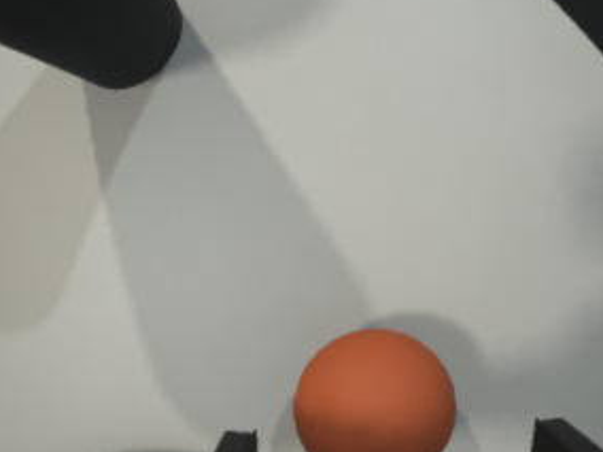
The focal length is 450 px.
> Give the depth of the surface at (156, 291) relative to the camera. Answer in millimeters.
183
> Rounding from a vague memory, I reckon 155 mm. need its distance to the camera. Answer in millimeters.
183
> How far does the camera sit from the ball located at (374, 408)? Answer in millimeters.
121
